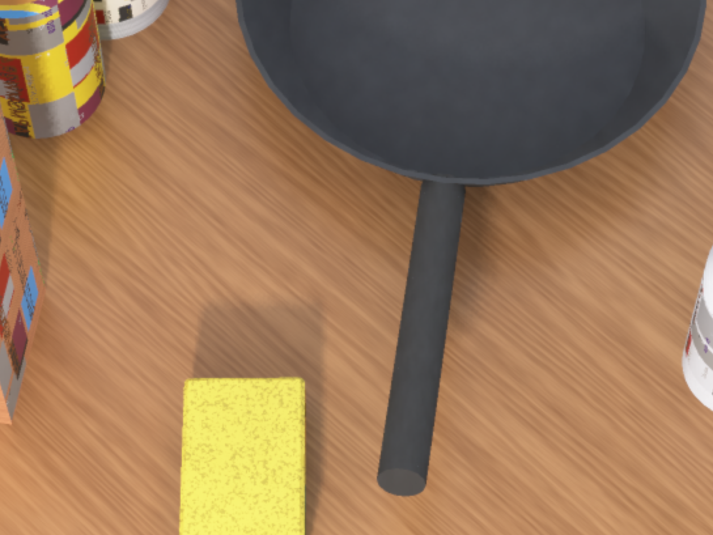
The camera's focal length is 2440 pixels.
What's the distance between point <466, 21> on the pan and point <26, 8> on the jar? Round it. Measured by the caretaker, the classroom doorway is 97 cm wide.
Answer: 25 cm
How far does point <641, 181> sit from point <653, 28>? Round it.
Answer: 9 cm
